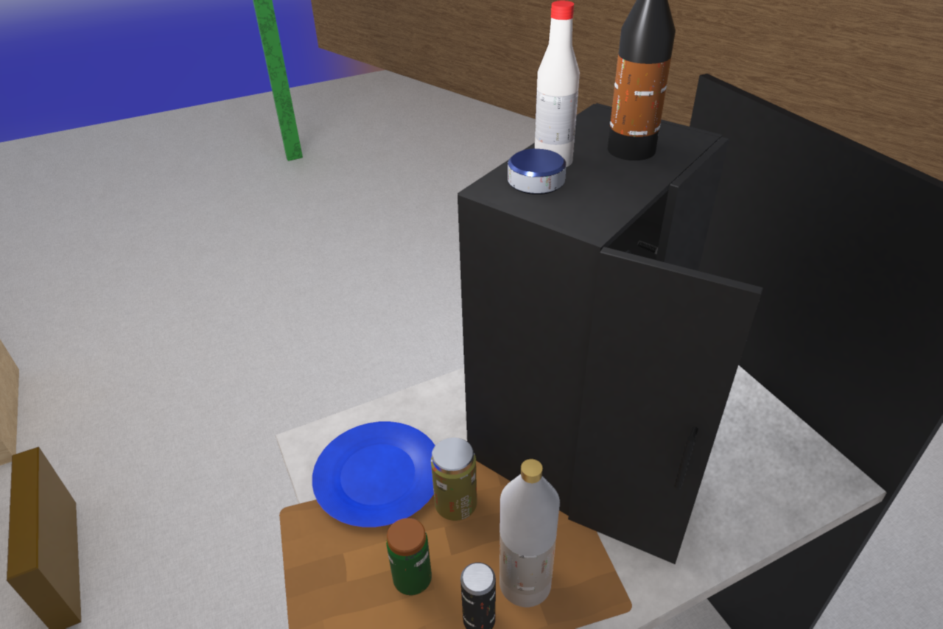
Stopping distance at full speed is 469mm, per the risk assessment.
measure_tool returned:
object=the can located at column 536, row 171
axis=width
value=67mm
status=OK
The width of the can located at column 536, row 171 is 67mm.
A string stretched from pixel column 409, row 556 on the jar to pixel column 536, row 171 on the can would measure 508mm.
